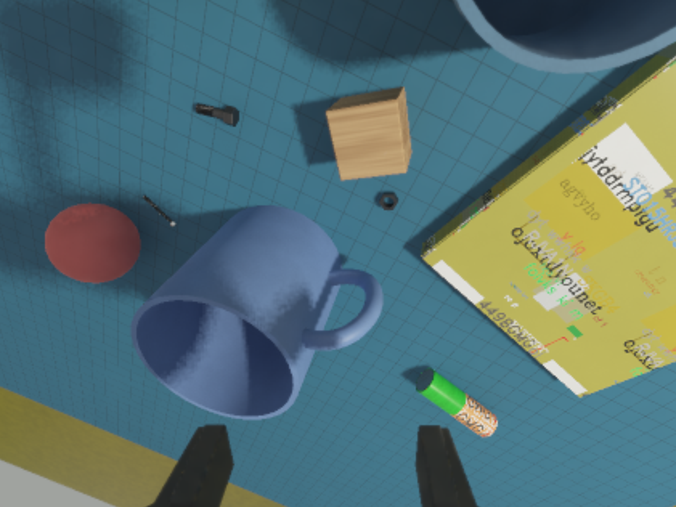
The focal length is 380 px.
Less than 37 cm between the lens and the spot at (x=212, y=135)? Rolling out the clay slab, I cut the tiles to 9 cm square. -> yes
